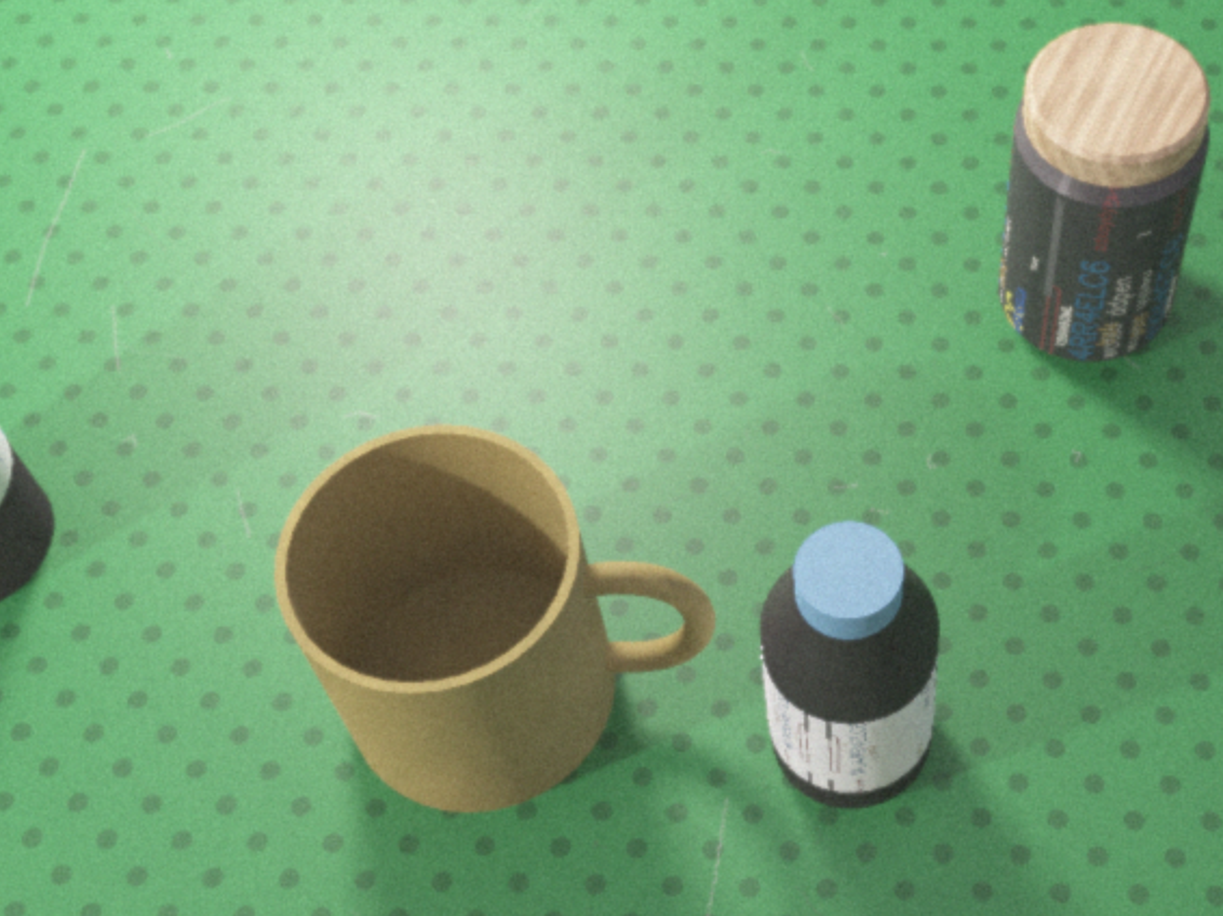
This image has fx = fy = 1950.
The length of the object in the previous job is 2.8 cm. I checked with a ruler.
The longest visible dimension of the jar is 12 cm.
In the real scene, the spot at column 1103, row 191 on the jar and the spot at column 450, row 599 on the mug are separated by 25.5 cm, point to point.
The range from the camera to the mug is 65.8 cm.
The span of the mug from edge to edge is 12.1 cm.
